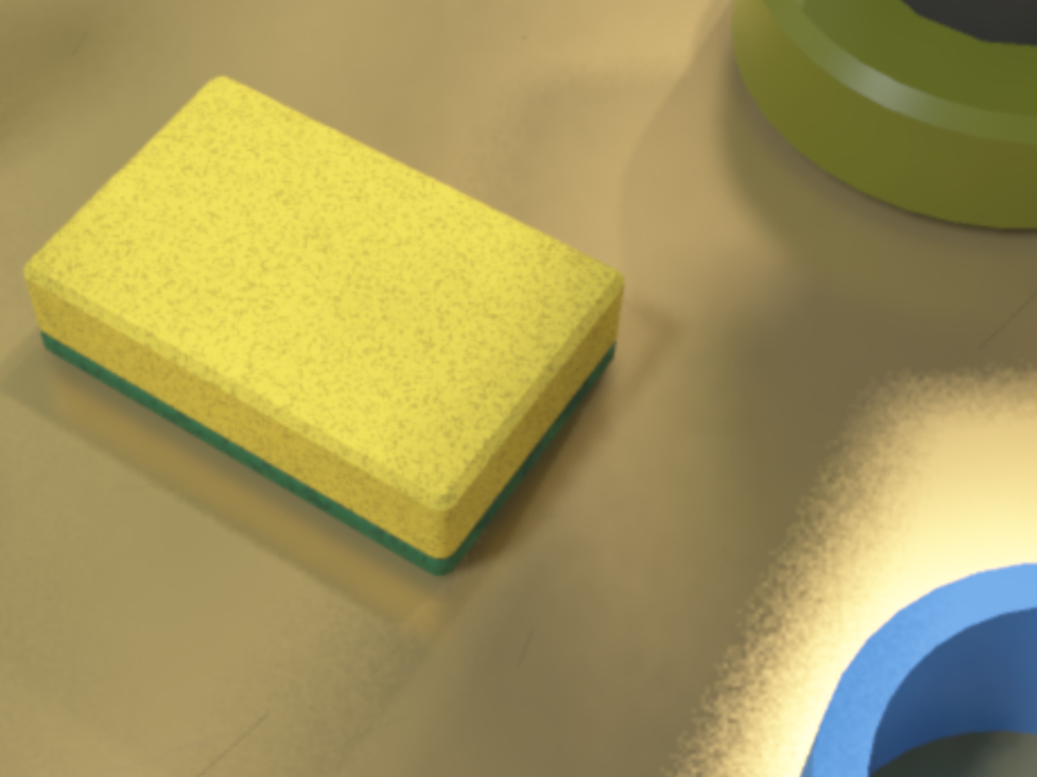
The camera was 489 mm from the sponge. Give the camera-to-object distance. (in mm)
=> 489
